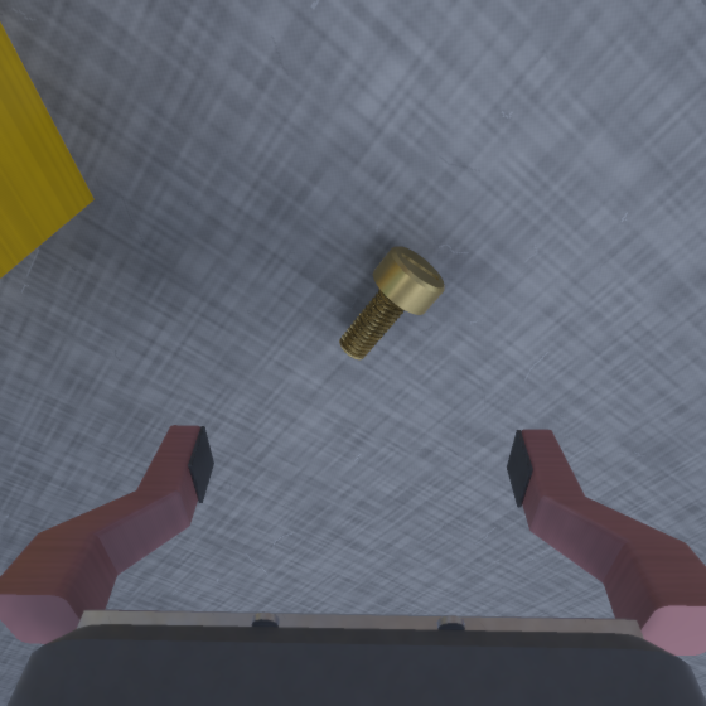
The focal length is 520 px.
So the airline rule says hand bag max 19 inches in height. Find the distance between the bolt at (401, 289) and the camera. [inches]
About 6.5 inches.
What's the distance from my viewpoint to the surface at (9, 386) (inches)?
About 8.6 inches.
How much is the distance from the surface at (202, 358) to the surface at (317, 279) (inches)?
About 2.4 inches.
